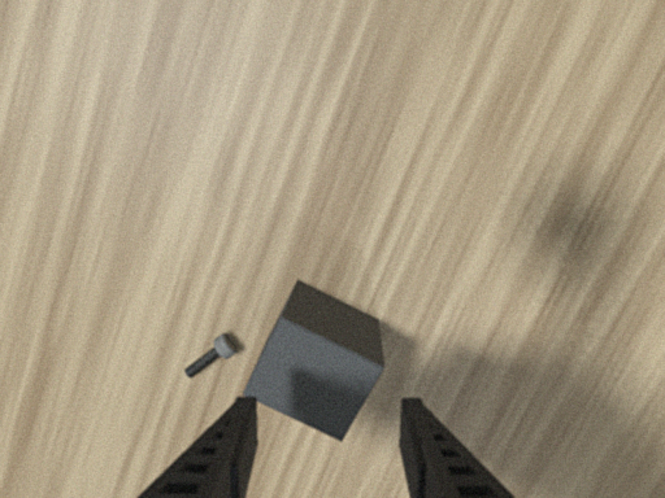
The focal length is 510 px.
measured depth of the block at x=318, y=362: 19 centimetres
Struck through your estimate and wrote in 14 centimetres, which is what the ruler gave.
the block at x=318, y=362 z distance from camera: 14 centimetres
